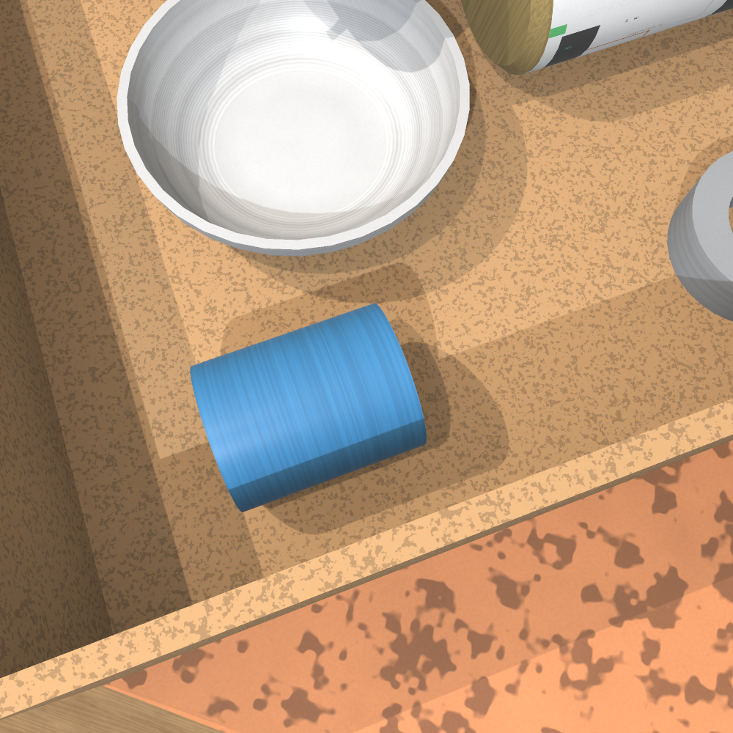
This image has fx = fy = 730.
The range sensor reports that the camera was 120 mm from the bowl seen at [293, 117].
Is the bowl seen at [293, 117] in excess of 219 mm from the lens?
no
